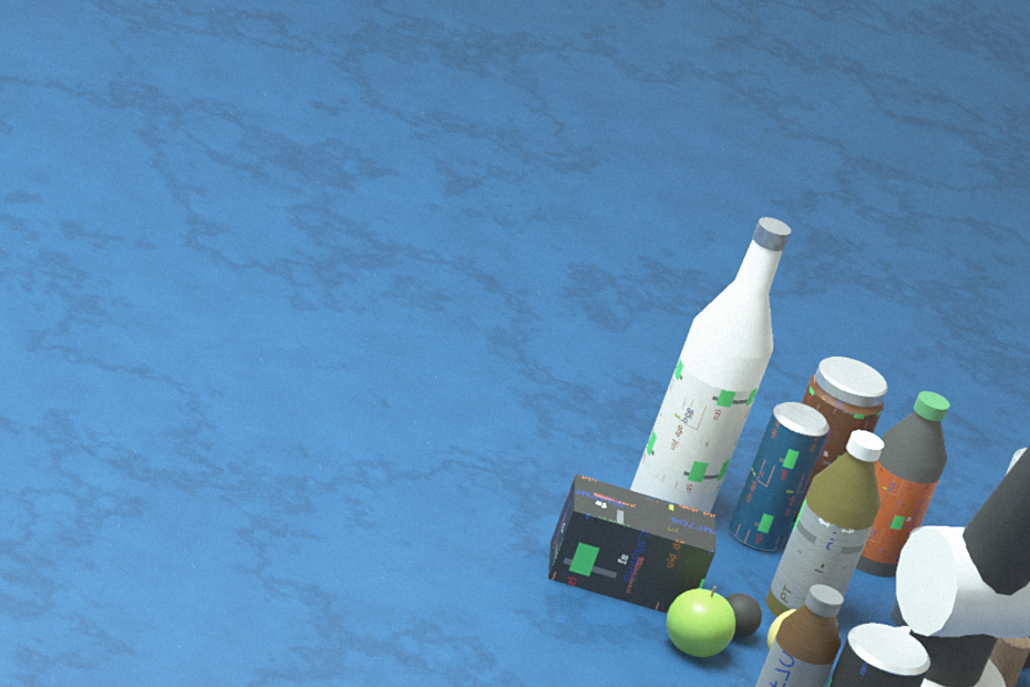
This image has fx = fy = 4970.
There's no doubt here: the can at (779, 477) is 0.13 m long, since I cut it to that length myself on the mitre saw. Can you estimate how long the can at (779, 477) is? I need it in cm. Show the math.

Actual span ≈ 13.0 cm (given)
No estimate is needed, so the answer is 13.0 cm.
